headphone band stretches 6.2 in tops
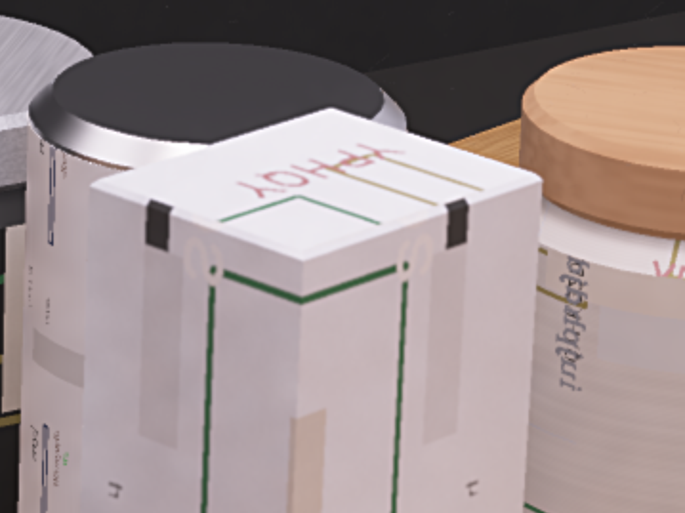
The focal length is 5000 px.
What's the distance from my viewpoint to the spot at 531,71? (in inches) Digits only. 148.8
